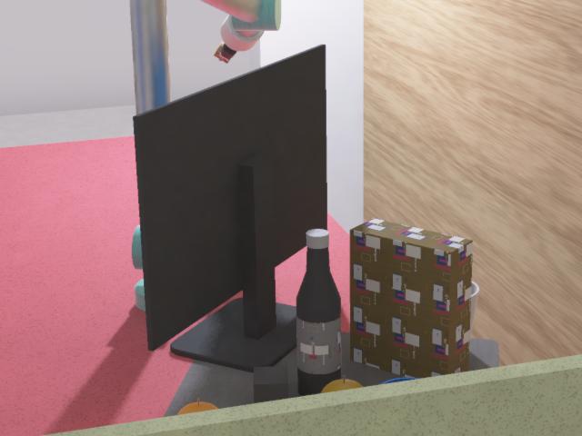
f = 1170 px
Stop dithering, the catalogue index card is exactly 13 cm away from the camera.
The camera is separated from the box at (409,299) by 159 cm.
